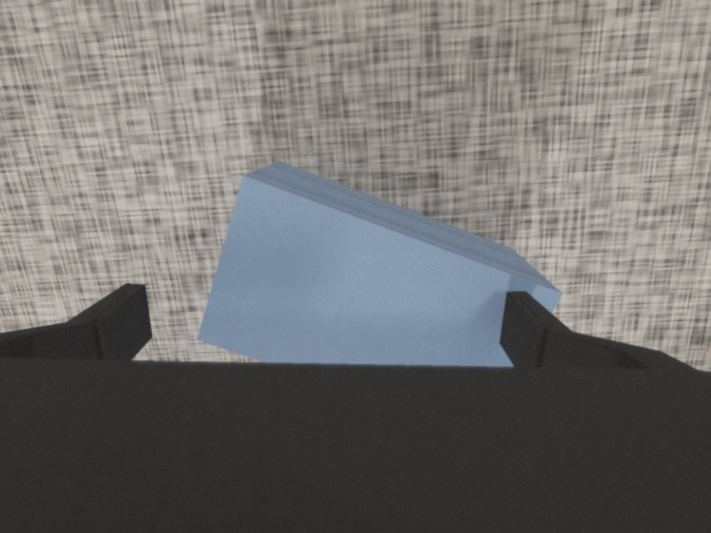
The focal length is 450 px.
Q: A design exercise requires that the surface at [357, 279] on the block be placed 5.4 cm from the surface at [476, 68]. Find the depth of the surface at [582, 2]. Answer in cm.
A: 16.2 centimetres.
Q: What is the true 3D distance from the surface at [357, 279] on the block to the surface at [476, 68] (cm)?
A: 9.5 centimetres.
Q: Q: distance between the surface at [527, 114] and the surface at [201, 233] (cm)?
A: 14.2 centimetres.
